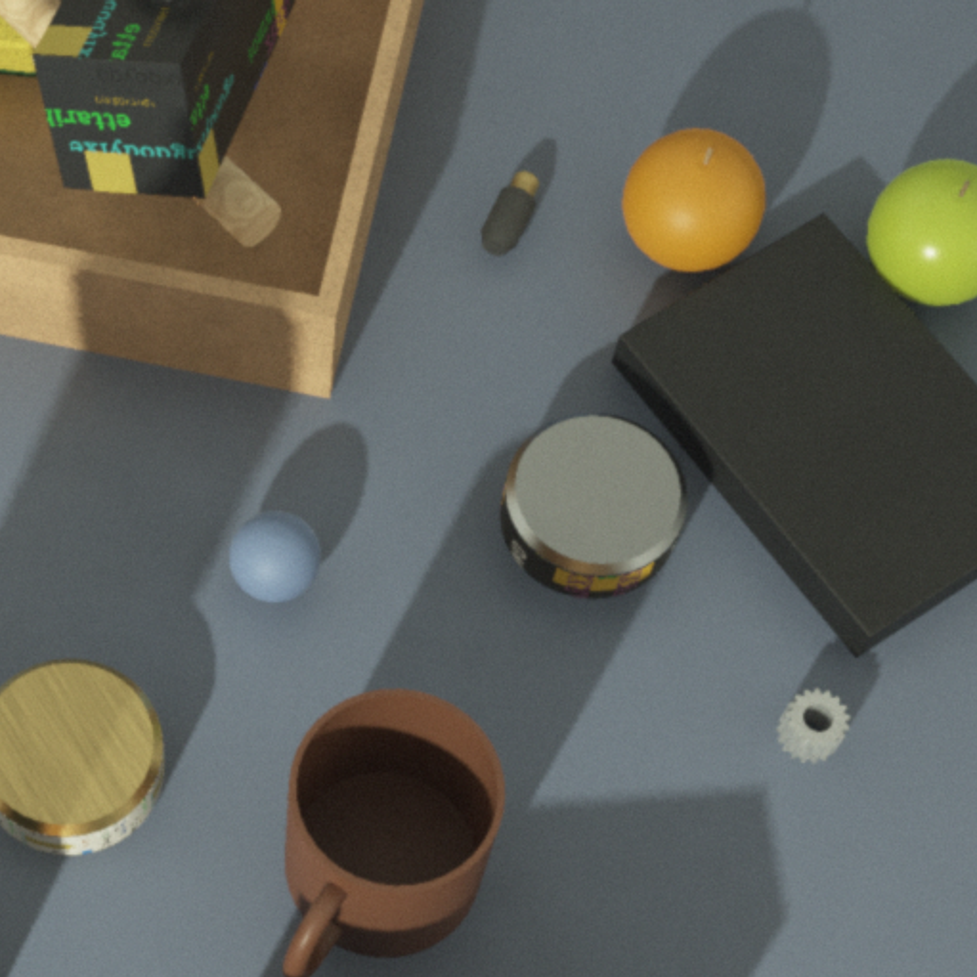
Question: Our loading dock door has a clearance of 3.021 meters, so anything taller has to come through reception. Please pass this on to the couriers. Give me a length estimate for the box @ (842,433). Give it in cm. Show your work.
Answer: Distance from the camera ~ 109.6 cm
Opposite edges: (718, 277), (970, 582)
Size in the image = sqrt((970 - 718)**2 + (582 - 277)**2) = 396 px
Focal length ~ 2310 px
Real size = distance from the camera * size in the image / focal length = 109.6 * 396 / 2310 = 18.8 cm
